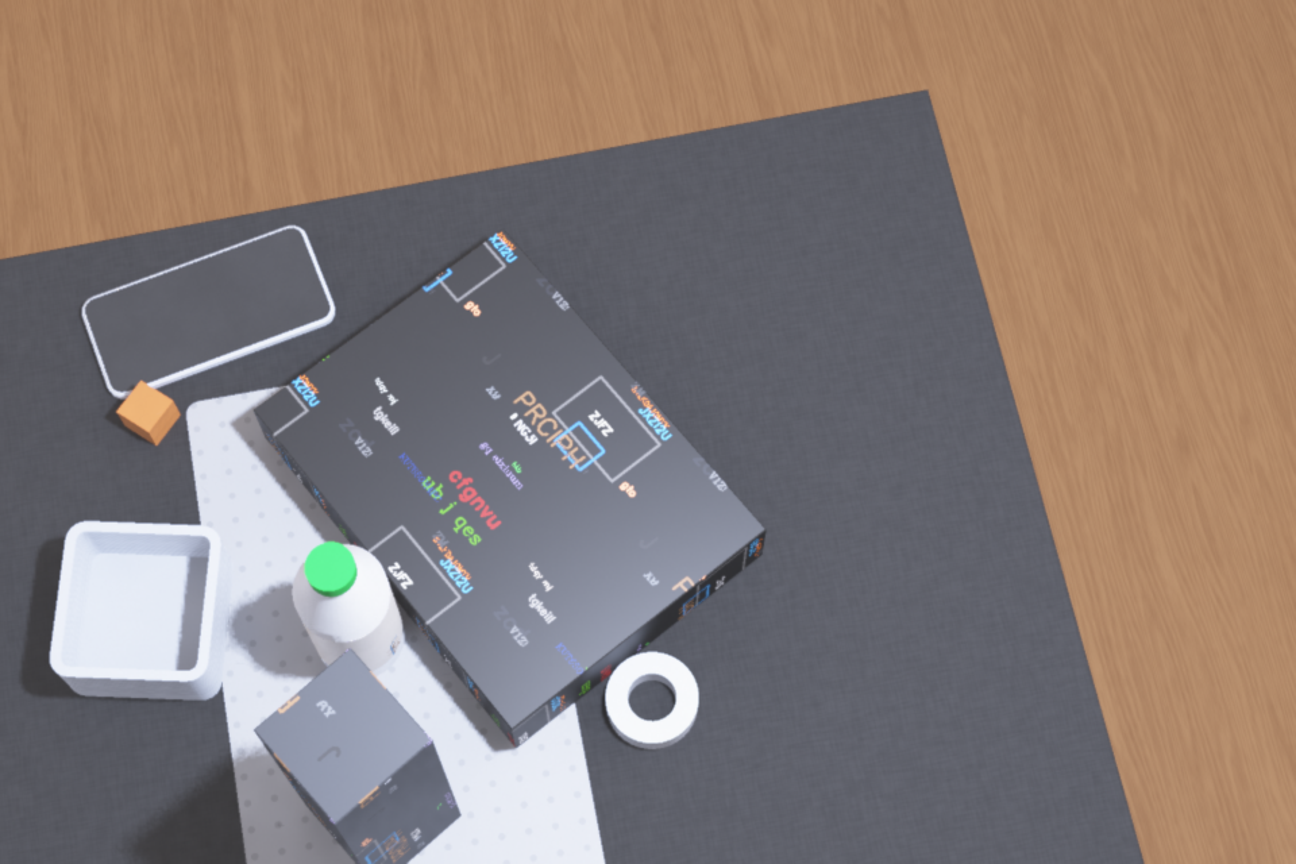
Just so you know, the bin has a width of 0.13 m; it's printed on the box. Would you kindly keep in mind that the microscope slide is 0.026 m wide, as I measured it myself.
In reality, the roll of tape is 0.07 m wide.
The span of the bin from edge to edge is 0.13 m.
